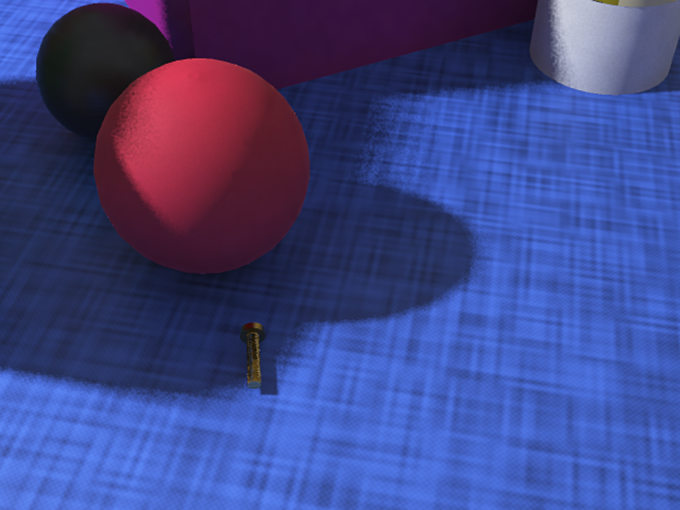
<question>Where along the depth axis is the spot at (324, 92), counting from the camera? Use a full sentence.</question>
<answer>The distance between the lens and the spot at (324, 92) is 382 mm.</answer>
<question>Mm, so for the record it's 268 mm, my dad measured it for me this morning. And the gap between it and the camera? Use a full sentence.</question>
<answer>Seen from the camera, the spot at (324, 92) lies at a depth of 268 mm.</answer>
